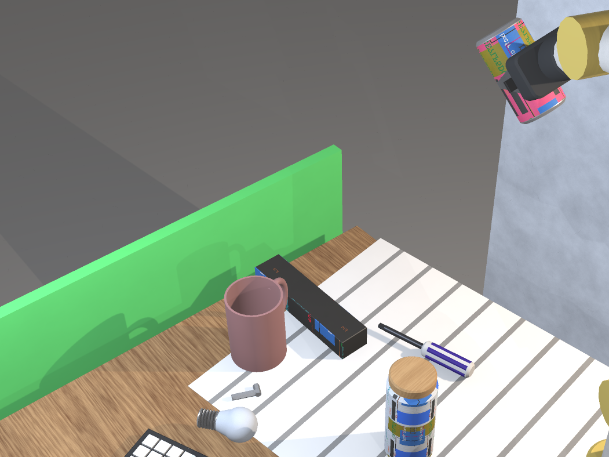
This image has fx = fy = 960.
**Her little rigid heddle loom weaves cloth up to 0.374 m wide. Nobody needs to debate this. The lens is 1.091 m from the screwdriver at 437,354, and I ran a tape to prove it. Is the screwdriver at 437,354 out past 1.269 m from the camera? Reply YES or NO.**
NO

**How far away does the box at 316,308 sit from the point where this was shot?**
1.138 m

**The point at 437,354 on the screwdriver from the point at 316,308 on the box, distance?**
0.152 m

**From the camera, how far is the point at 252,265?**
1.27 m

